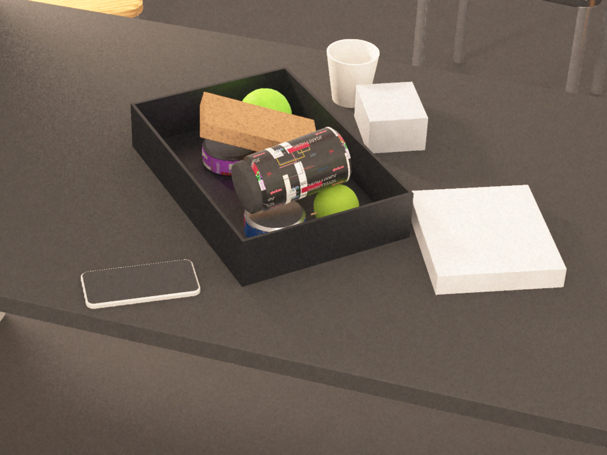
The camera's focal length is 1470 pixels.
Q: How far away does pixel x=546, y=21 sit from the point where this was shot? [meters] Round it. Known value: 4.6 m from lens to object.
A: 4.6 m
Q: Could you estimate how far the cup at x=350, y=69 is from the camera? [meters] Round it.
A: roughly 2.5 m
